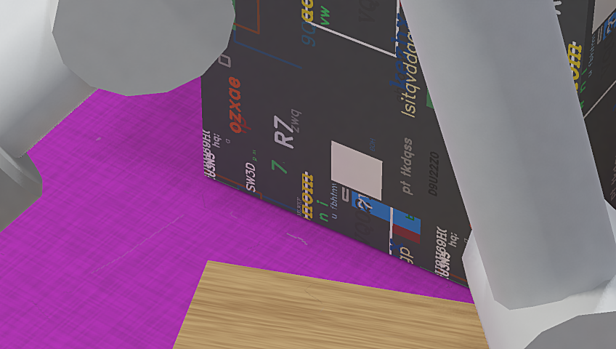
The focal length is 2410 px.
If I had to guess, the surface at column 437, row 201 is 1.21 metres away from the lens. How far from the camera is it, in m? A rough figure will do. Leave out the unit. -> 1.05
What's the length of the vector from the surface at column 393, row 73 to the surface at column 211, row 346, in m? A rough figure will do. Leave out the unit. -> 0.14
